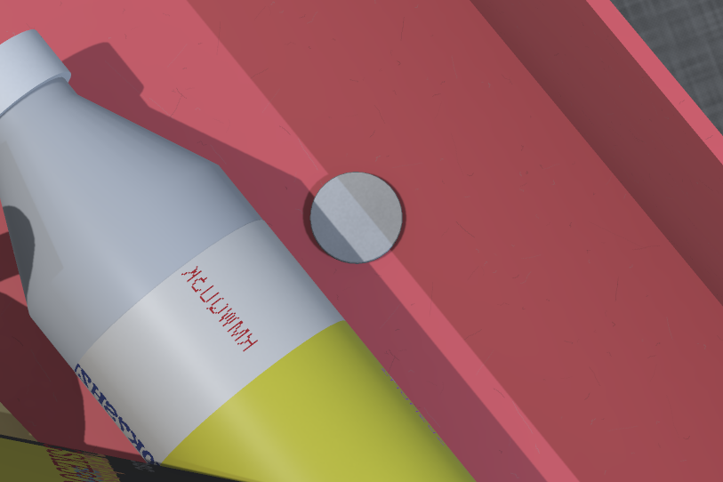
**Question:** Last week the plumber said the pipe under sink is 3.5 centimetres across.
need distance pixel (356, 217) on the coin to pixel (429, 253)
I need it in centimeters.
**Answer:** About 2 centimetres.

